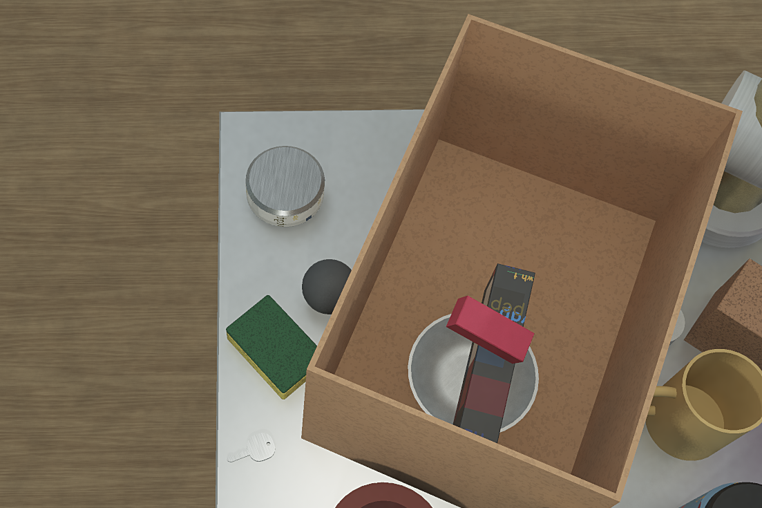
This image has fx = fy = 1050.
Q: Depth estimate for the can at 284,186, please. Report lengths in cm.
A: Roughly 112 centimetres
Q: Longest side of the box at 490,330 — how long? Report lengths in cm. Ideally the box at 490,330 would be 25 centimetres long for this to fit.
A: Roughly 8 centimetres
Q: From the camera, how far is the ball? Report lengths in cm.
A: Roughly 105 centimetres
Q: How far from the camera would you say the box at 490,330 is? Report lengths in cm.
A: Roughly 91 centimetres
